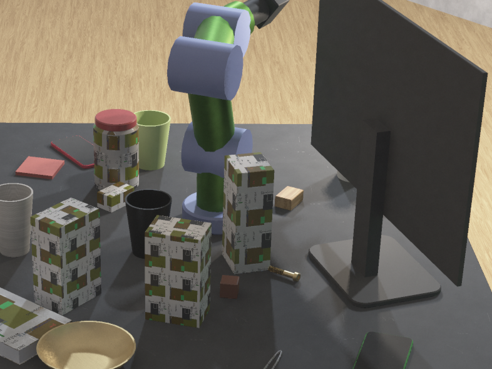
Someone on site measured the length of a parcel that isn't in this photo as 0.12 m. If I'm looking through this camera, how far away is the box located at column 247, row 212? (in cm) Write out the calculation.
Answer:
Real size ≈ 20.6 cm
Endpoints: (246, 271), (249, 152)
Size in pixels = √((249 − 246)² + (271 − 152)²) = 119 px
Focal length ≈ 1370 px
Depth = focal length × real size ÷ size in pixels = 1370 × 20.6 ÷ 119 = 237.2 cm
